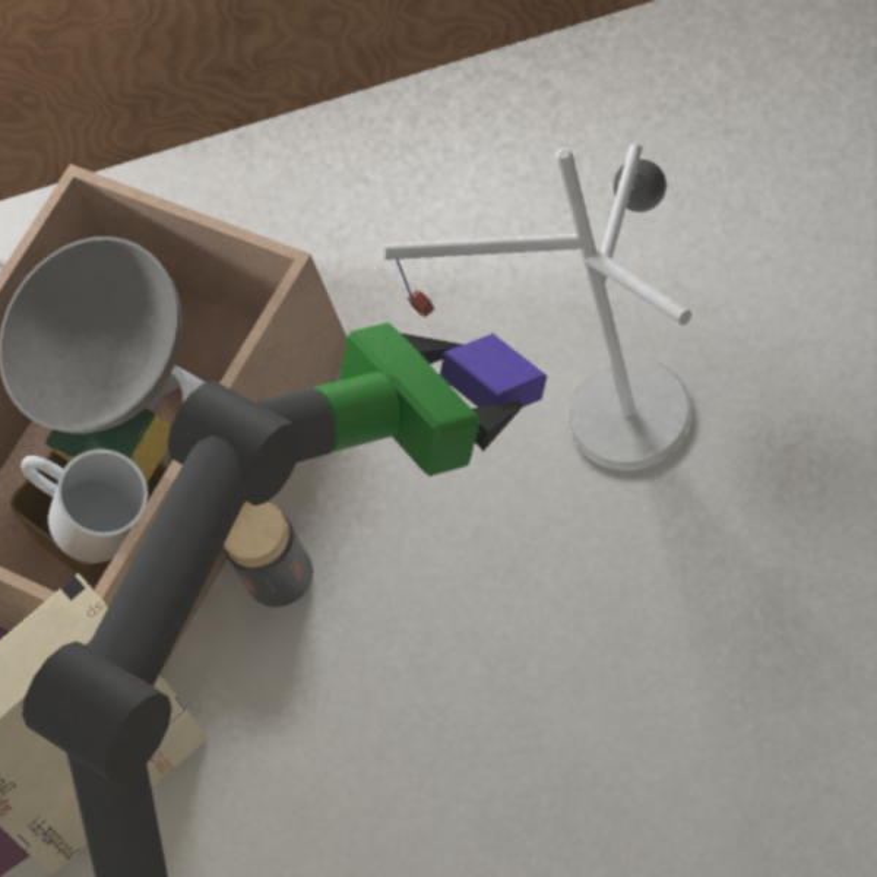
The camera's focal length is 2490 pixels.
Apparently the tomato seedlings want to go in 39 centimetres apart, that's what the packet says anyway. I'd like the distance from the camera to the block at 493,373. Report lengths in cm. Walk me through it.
Real span ≈ 6.9 cm
Edge pixels: (457, 348), (528, 404)
Span in pixels = √((528 - 457)² + (404 - 348)²) = 90 px
Distance from the camera = focal length × real span / span in pixels = 2490 × 6.9 / 90 = 190.9 cm
